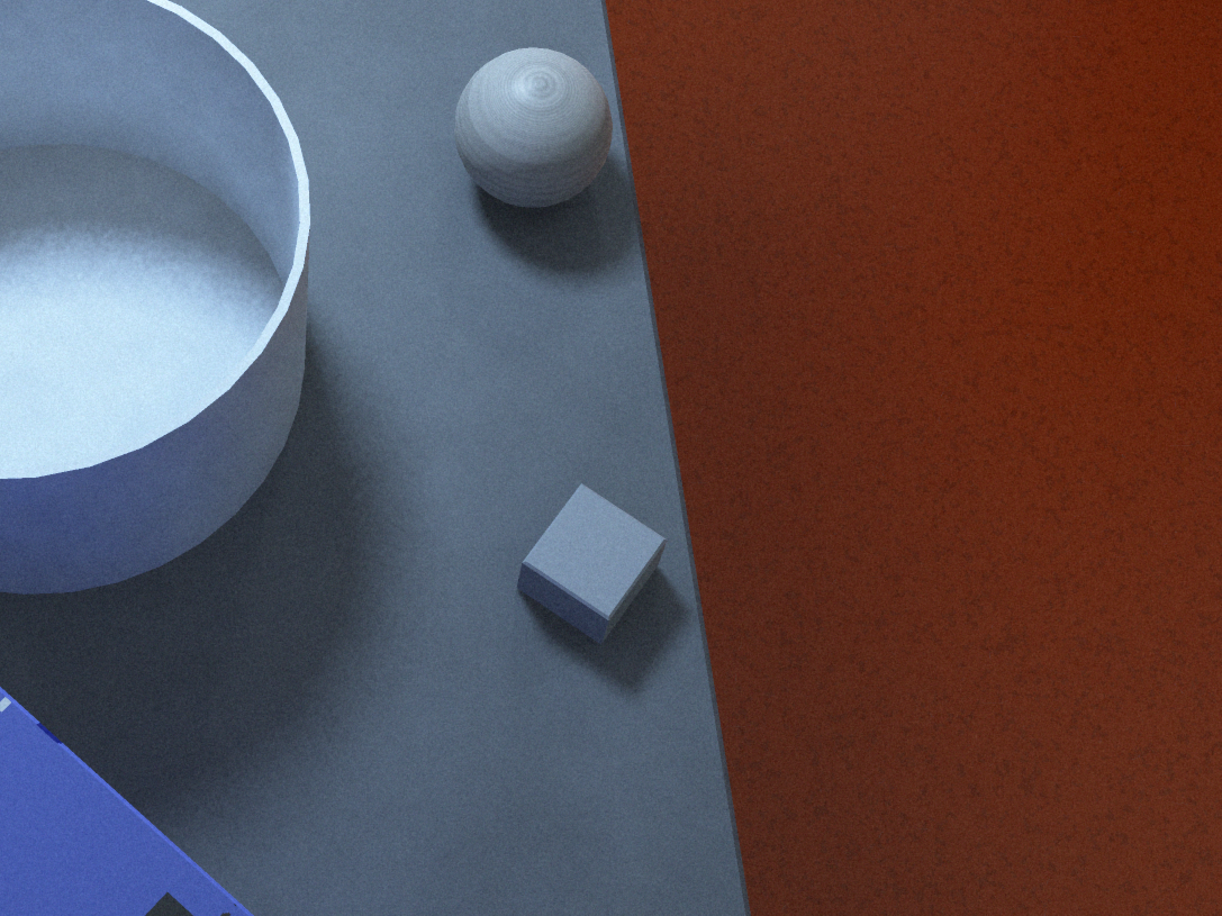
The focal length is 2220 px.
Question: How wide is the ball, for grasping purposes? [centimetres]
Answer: 5.2 cm

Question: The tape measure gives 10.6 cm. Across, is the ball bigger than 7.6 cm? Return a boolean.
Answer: true

